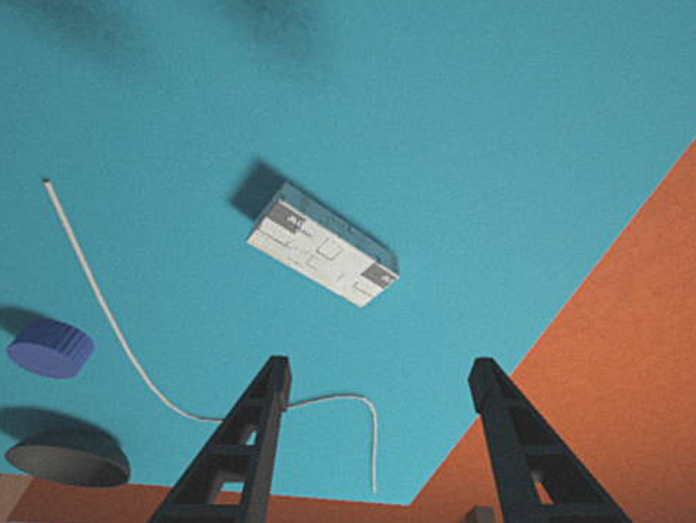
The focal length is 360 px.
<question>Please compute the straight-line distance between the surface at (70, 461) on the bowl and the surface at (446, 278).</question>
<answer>556 millimetres.</answer>
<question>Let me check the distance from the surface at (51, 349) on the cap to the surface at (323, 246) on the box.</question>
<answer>251 millimetres.</answer>
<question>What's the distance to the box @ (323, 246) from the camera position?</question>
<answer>222 millimetres.</answer>
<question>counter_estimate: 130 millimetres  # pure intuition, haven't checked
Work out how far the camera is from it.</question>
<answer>222 millimetres.</answer>
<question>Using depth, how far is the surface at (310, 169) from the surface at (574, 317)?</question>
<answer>1532 millimetres.</answer>
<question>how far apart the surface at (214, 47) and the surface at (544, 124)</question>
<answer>168 millimetres.</answer>
